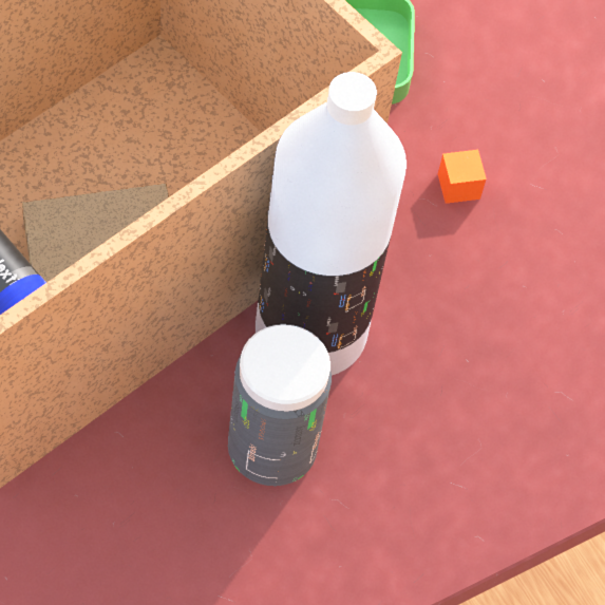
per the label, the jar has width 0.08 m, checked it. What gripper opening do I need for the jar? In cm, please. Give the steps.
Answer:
Real size ≈ 8.0 cm (given)
No estimate is needed, so the answer is 8.0 cm.
